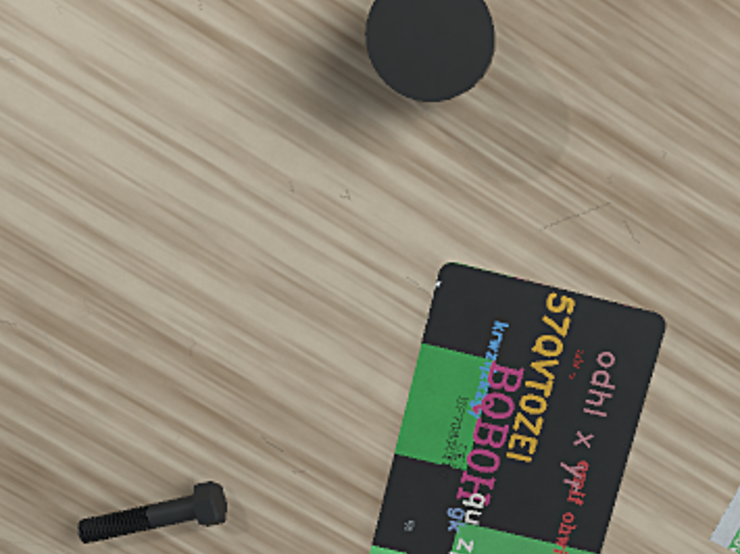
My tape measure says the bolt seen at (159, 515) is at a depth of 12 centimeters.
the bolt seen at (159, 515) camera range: 12 centimeters
